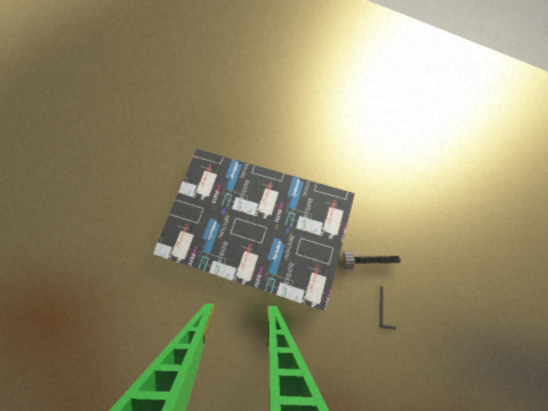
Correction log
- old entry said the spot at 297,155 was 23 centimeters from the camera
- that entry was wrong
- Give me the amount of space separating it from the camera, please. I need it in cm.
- 36 centimeters
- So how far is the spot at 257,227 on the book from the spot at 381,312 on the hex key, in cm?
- 15 centimeters
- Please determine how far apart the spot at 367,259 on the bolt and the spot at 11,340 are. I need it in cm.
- 38 centimeters
